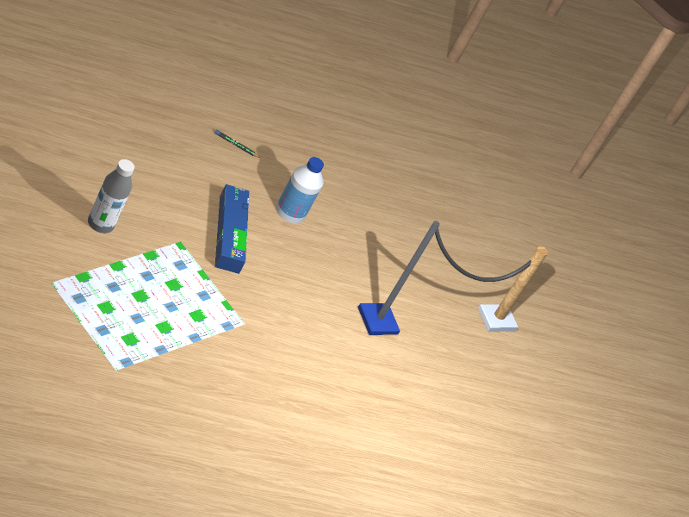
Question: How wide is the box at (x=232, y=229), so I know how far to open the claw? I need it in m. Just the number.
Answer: 0.05

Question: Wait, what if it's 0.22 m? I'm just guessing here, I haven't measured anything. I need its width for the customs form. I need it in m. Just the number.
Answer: 0.05

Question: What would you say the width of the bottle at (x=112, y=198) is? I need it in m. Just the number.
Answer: 0.05

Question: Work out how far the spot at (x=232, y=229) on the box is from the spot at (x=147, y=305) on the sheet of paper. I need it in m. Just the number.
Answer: 0.25

